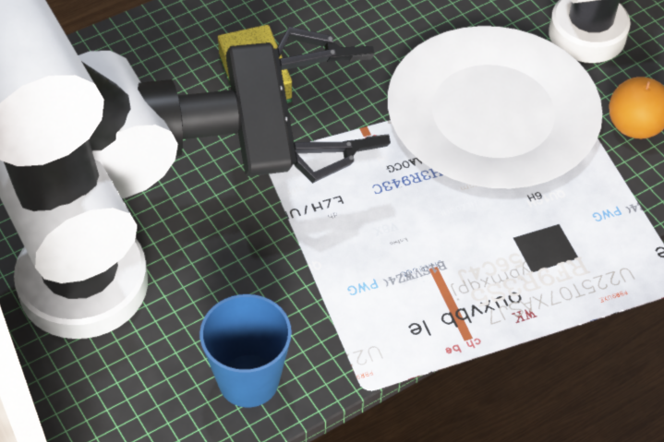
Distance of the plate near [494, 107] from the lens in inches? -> roughly 61.5 inches
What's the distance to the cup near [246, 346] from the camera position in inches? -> roughly 53.1 inches
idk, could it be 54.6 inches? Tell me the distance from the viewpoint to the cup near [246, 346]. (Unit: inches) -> roughly 53.1 inches
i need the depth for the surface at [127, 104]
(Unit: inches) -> roughly 51 inches
